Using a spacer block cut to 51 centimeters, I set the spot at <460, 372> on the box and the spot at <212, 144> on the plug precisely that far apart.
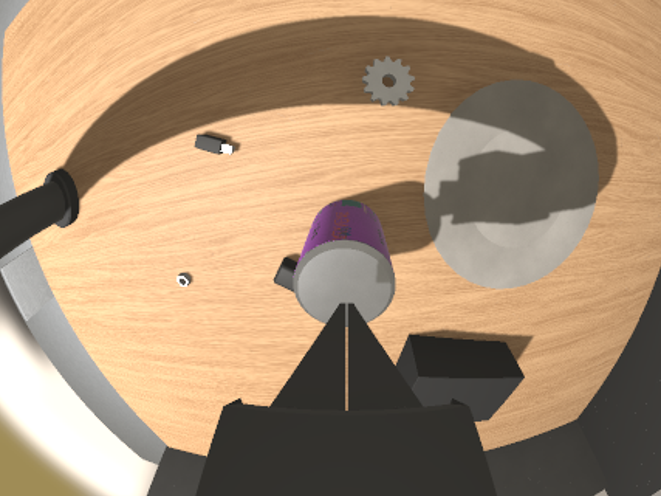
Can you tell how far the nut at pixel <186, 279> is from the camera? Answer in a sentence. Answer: It's 44.5 centimeters away.
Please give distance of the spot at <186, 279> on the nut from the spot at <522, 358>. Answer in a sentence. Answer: I get 71.6 centimeters.
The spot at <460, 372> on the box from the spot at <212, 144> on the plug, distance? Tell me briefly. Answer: From what you told me, 51 centimeters.
